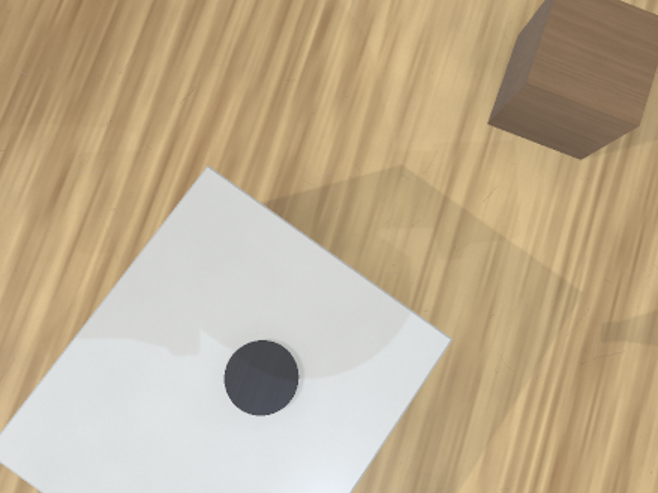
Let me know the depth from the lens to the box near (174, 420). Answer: about 20.1 cm
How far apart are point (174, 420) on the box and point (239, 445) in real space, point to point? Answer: about 2.4 cm
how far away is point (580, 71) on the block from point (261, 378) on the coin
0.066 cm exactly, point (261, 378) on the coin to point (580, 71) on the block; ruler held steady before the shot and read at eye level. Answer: It looks closer to 19.4 cm, so I'd double-check that 0.066 cm.
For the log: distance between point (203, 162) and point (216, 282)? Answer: about 11.1 cm
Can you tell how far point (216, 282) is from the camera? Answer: about 20.8 cm
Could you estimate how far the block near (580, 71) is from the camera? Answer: about 26 cm
